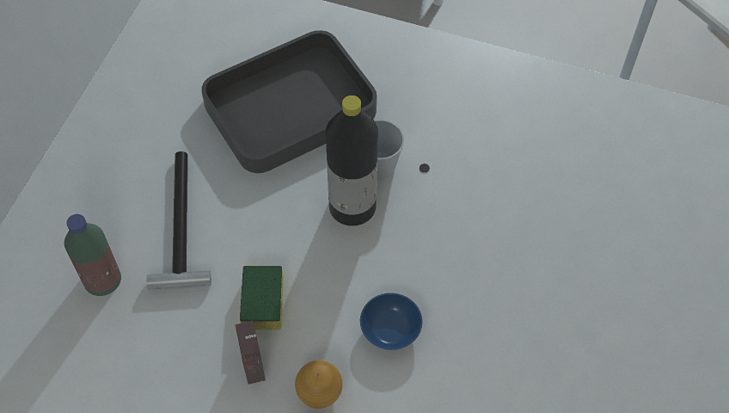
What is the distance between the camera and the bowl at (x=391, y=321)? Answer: about 1.74m
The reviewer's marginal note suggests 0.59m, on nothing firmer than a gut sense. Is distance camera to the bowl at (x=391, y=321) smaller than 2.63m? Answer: yes
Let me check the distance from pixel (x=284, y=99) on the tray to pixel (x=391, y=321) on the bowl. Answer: about 0.53m
